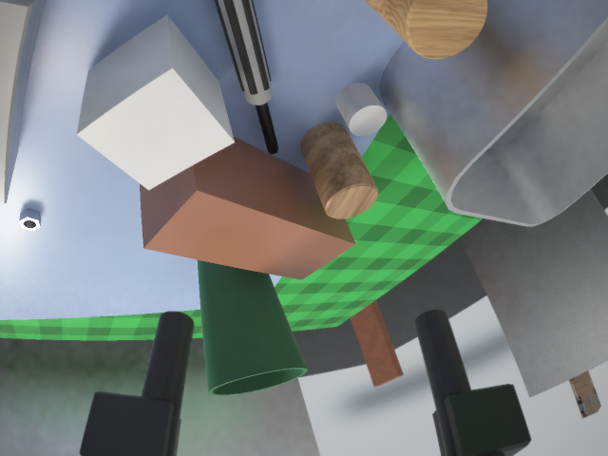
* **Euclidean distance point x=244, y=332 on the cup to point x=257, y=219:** 8.6cm.
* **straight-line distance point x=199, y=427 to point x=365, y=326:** 147.7cm.
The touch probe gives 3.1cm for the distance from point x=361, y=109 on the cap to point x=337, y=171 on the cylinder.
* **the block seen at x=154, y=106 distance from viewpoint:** 11cm.
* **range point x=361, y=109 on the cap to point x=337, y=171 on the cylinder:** 3.1cm.
